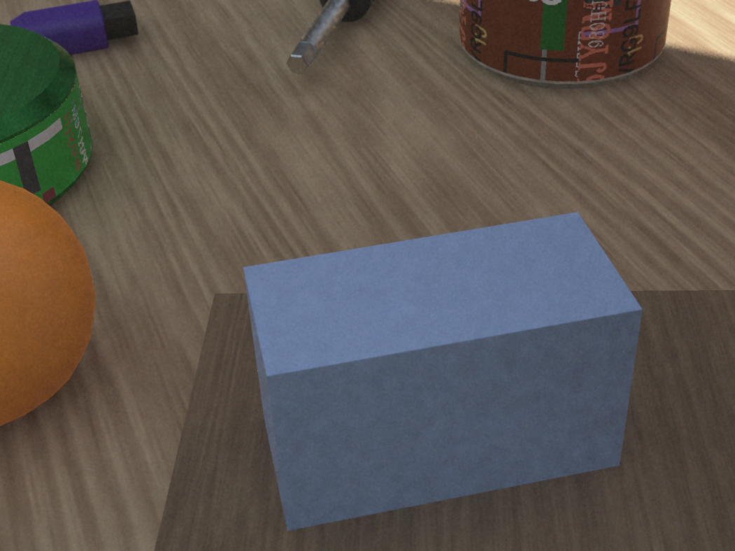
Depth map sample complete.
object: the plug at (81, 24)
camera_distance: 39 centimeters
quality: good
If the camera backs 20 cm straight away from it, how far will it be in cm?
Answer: That would be 59 cm.
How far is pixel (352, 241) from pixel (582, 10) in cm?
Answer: Straight line: 11 cm.
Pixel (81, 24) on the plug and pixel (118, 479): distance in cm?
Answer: It comes to 21 cm.
